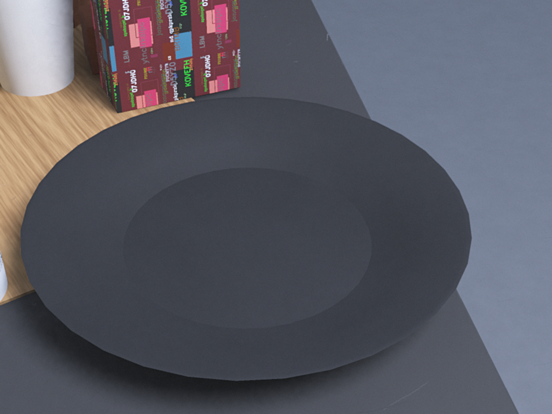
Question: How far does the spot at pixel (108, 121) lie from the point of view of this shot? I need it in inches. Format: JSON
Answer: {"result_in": 23}

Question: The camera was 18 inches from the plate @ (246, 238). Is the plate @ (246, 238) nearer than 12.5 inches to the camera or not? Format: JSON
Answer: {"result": false}

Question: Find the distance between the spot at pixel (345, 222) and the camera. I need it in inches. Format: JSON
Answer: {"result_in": 18.5}

